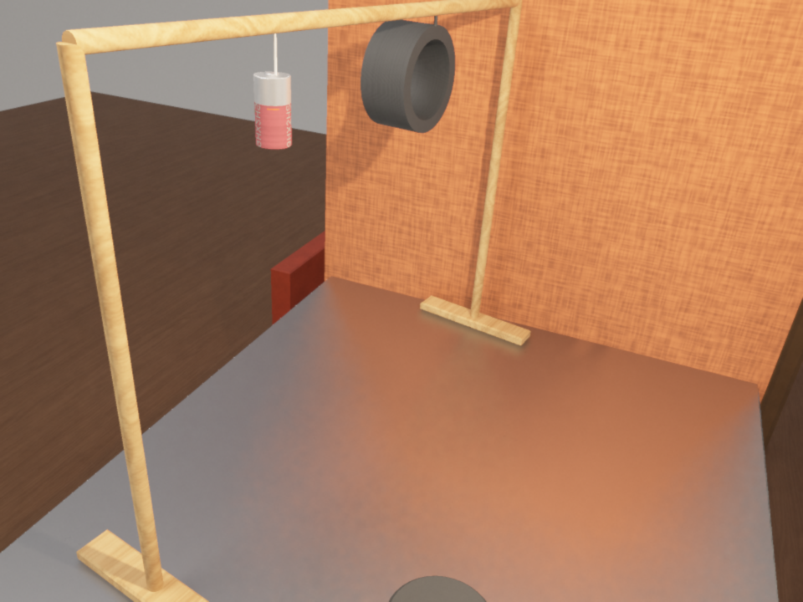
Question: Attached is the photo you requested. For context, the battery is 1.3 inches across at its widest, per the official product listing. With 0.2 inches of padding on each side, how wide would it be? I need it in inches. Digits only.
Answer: 1.7

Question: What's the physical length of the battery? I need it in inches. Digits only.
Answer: 2.8

